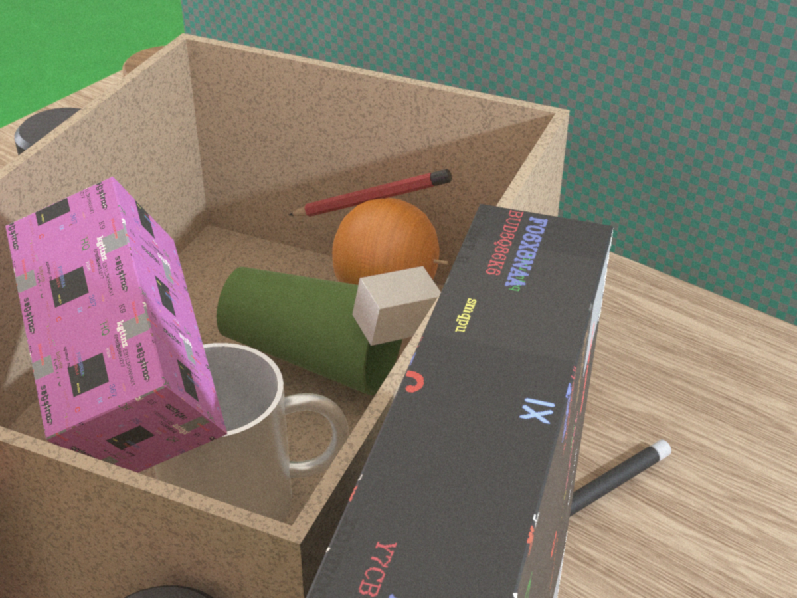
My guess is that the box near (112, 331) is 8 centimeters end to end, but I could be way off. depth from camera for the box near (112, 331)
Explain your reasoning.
Physical size ≈ 15.1 cm
Edge pixels: (69, 196), (145, 469)
Size in pixels = √((145 − 69)² + (469 − 196)²) = 283 px
Focal length ≈ 1120 px
Distance from the camera = focal length × physical size / size in pixels = 1120 × 15.1 / 283 = 59.8 cm
